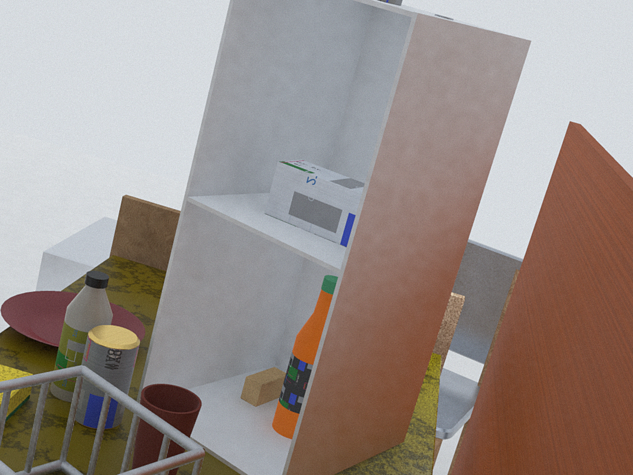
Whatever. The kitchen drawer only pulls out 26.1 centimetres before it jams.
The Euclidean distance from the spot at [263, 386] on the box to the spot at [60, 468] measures 36.1 centimetres.
